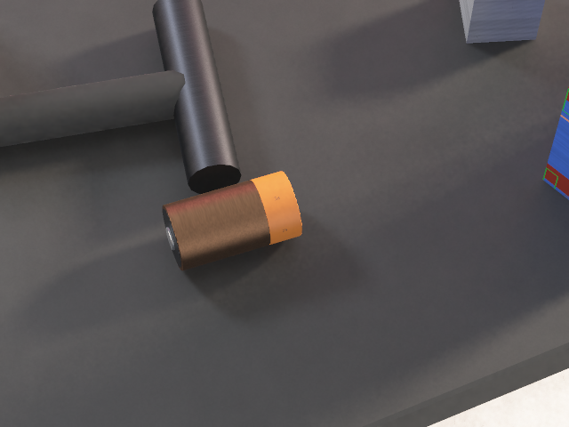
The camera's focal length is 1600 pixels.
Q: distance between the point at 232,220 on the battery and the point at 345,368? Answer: 88mm
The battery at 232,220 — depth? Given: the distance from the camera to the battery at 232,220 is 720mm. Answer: 720mm
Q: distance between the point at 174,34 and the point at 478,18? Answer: 150mm
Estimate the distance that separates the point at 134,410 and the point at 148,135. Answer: 145mm
